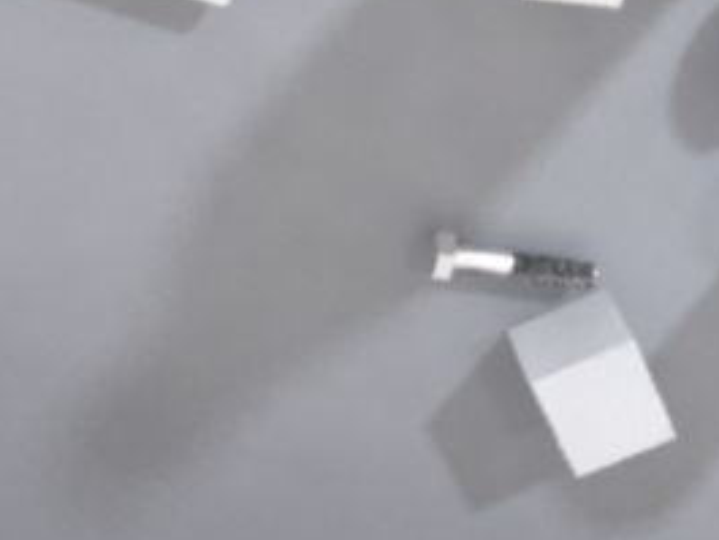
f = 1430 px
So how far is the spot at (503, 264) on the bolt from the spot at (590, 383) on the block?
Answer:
1.6 inches.
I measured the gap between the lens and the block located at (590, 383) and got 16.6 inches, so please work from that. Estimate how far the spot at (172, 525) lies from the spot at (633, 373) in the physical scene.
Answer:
6.2 inches.
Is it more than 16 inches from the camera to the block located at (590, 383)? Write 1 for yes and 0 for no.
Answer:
1
